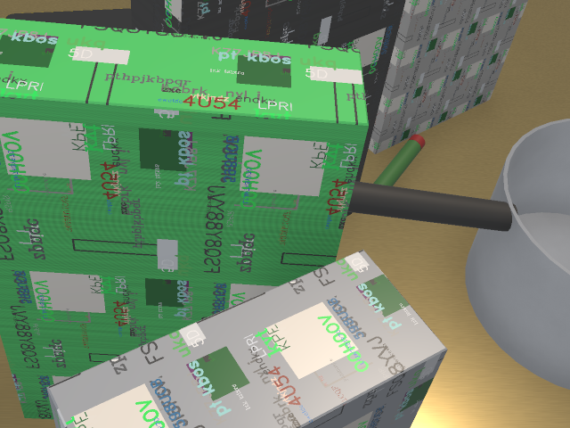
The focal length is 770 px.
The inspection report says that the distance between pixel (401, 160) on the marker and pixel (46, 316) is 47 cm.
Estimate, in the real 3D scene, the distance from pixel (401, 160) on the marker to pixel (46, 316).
47 cm.

